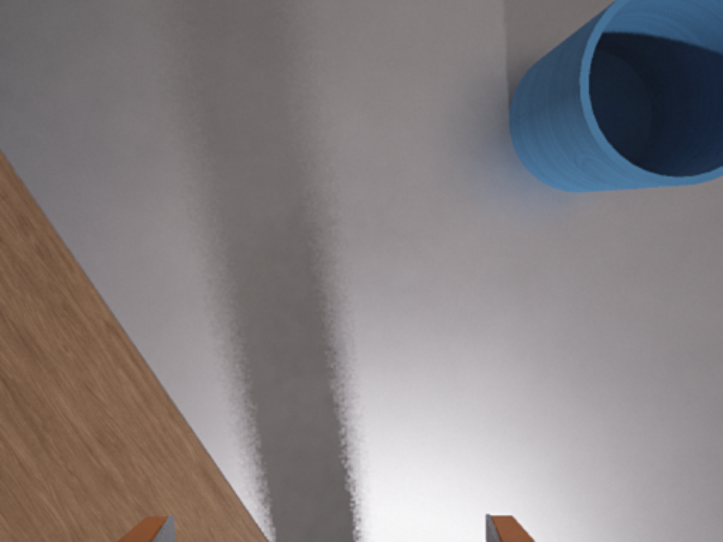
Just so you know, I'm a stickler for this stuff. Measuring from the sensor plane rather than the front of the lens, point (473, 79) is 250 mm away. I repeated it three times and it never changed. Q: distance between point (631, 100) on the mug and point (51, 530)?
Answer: Approximately 1028 mm
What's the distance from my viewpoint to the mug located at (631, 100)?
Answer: Approximately 249 mm
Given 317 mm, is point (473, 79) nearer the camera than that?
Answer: Yes
